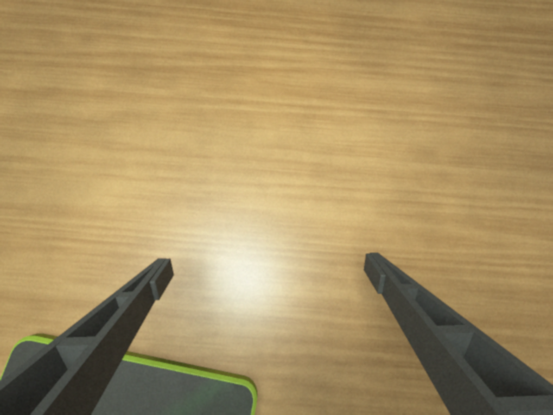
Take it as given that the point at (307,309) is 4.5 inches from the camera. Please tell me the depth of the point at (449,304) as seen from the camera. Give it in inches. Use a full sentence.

The point at (449,304) has a depth from the camera of 4.6 inches.

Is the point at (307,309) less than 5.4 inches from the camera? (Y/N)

Y.

